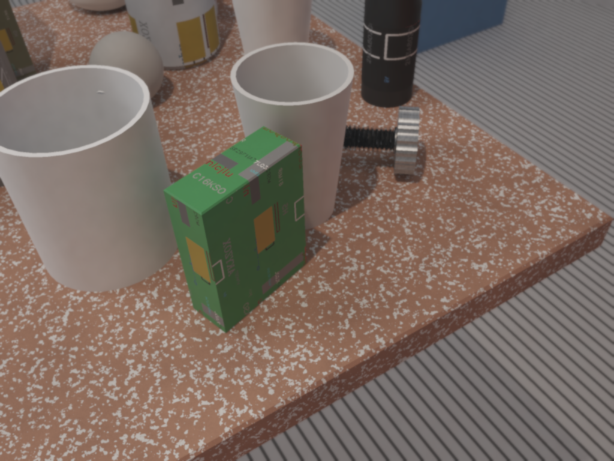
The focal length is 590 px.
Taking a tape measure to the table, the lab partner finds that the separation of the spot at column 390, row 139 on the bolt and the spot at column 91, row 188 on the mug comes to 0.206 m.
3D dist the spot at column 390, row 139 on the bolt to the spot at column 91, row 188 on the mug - 0.206 m
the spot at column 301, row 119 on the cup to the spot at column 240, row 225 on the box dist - 0.07 m
